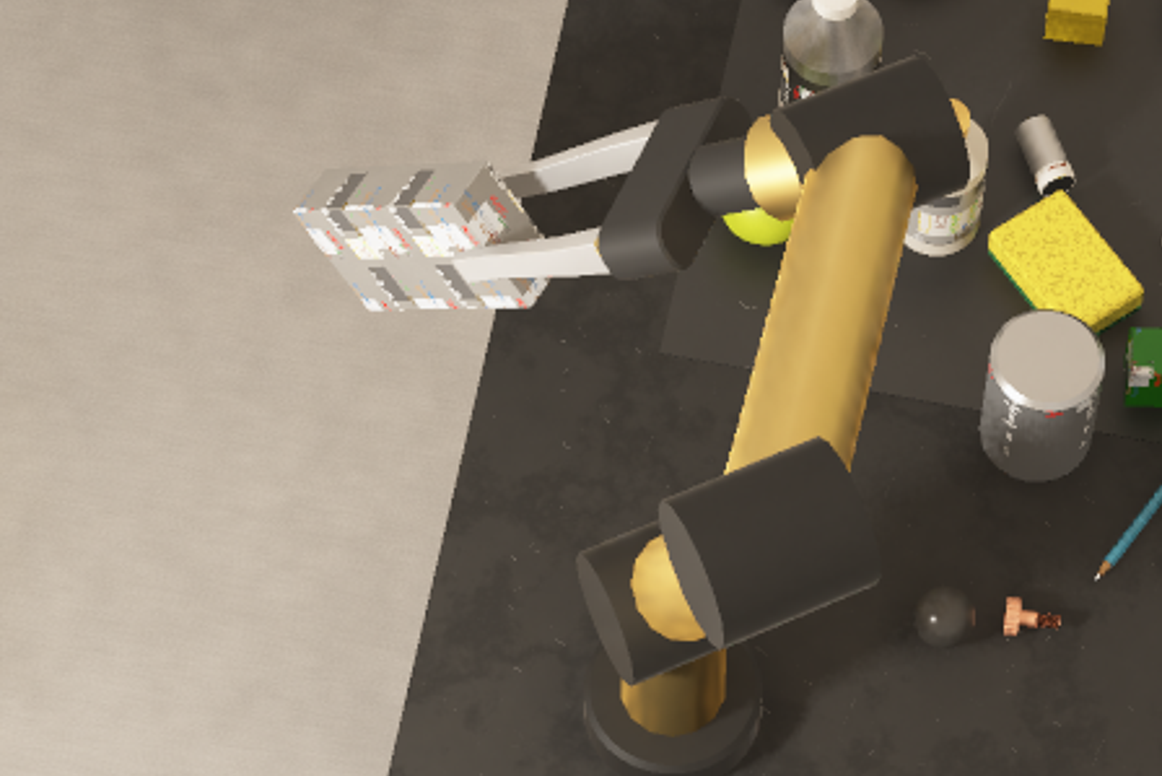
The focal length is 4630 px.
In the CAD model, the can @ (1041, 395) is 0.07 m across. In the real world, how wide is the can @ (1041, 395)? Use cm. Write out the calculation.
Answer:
Real span ≈ 7.0 cm (as stated)
Answer: 7.0 cm
